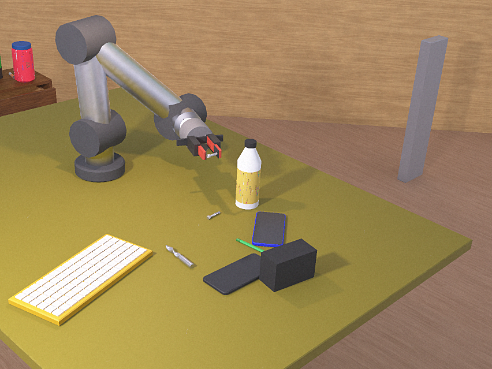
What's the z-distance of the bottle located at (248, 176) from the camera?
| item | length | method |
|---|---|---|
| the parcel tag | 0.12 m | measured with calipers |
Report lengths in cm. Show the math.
Real span ≈ 18.2 cm
Opposite edges: (246, 208), (250, 138)
Apparent span = √((250 - 246)² + (208 - 138)²) = 70 px
Focal length ≈ 720 px
Depth = focal length · real span / apparent span = 720 · 18.2 / 70 = 187.2 cm
